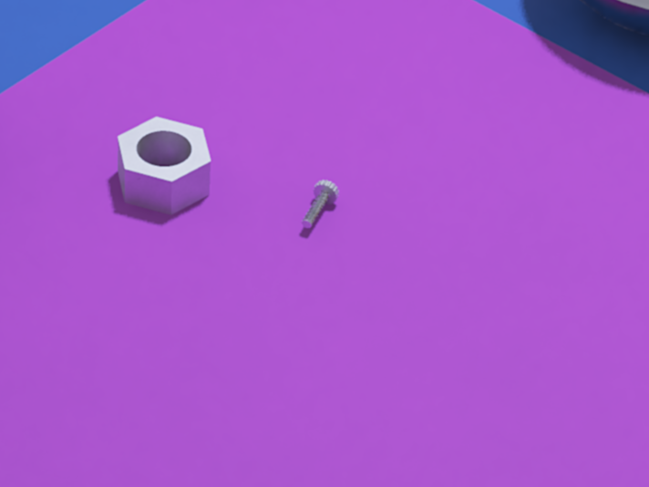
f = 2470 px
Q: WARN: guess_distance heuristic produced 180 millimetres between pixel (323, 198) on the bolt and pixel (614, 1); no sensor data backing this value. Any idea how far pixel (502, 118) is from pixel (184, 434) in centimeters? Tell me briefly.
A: roughly 21.1 centimeters
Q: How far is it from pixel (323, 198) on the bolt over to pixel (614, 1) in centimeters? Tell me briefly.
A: About 15 centimeters.
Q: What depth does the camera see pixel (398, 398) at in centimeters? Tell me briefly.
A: 85.4 centimeters or so.
